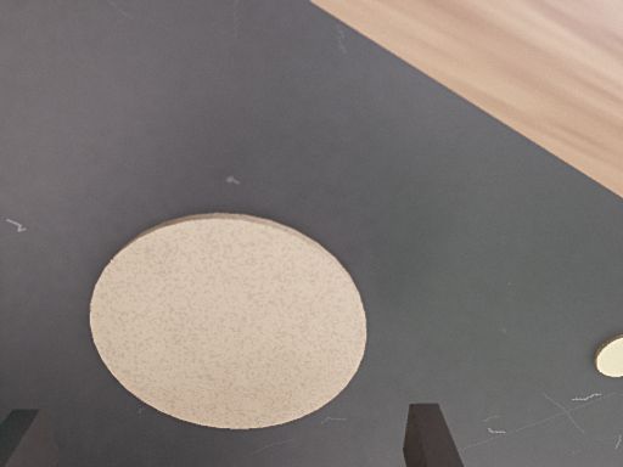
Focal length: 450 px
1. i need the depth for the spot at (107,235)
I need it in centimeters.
14.9
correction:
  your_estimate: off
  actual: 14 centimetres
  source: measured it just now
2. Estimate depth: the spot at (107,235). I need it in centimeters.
14
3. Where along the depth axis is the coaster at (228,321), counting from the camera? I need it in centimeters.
15.3
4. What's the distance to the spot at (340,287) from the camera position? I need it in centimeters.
14.6
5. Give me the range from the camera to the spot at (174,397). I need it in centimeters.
17
